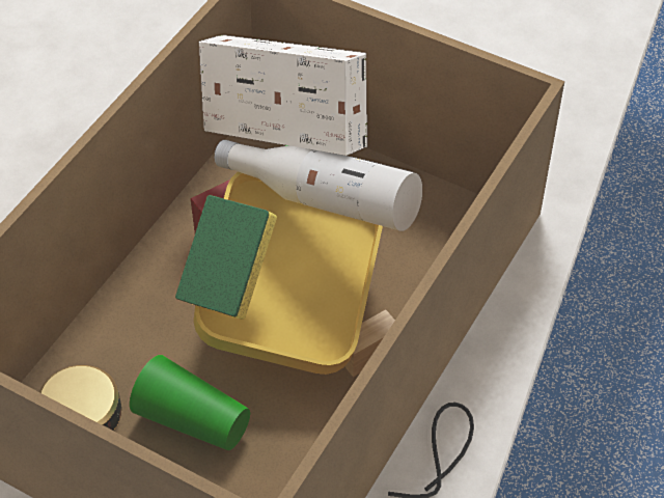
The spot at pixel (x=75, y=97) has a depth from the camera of 5.8 feet.
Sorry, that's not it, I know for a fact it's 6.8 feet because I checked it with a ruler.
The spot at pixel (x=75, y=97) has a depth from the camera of 6.8 feet.
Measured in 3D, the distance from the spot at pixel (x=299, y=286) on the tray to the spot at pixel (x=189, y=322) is 0.6 feet.
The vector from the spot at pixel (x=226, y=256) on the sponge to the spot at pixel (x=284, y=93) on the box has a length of 0.7 feet.
